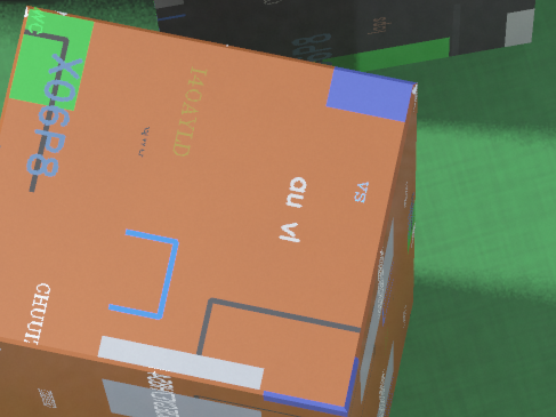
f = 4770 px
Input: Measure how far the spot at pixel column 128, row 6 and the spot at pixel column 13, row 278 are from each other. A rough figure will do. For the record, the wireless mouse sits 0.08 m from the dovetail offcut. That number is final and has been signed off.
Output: 0.23 m.
